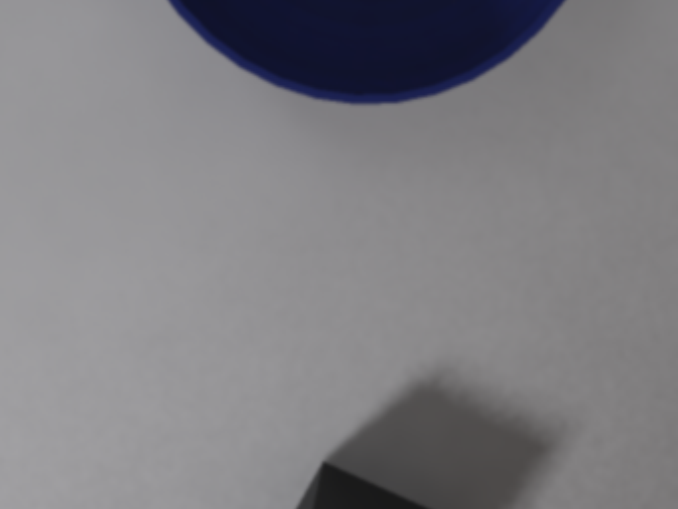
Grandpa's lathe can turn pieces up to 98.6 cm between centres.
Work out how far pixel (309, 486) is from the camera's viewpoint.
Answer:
44.6 cm
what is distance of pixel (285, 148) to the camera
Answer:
39.4 cm
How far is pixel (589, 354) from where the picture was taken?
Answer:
41.3 cm
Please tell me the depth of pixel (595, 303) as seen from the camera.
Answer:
40.4 cm
